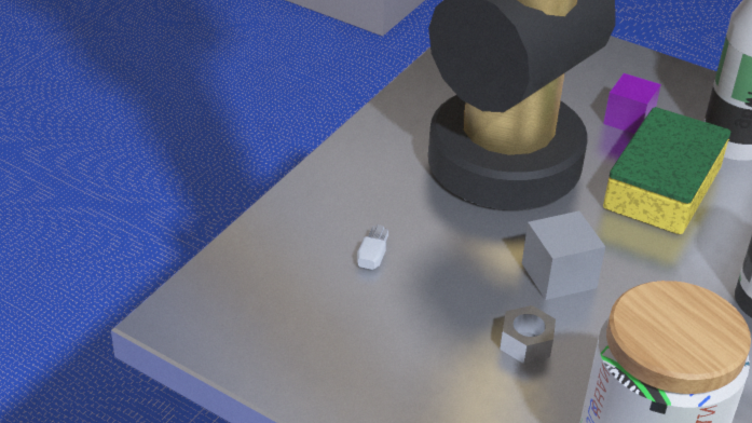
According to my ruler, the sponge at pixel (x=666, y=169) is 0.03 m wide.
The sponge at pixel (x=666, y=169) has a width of 0.03 m.
